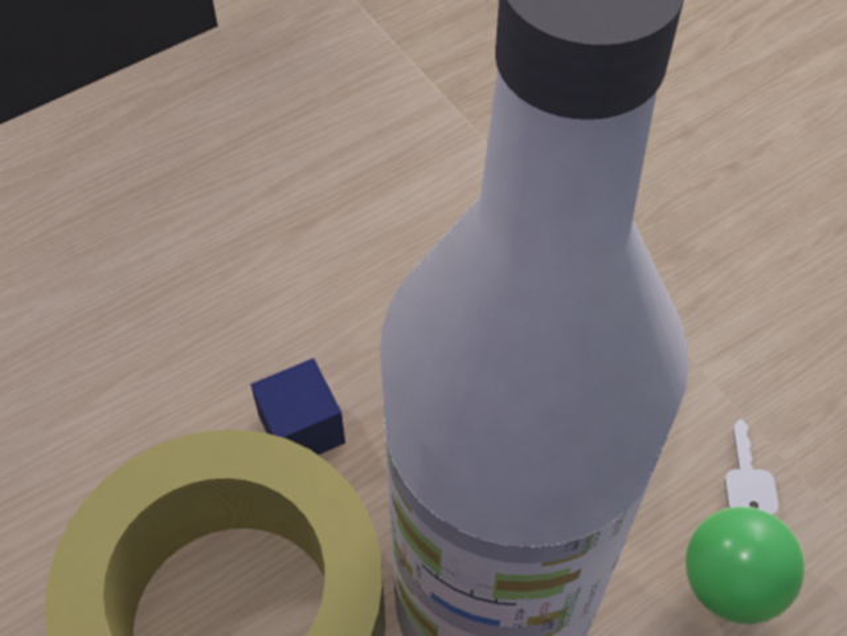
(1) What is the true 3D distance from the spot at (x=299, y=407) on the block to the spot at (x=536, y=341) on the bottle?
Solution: My estimate is 227 mm.
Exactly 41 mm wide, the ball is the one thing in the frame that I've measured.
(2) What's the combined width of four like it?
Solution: That would be 164 mm.
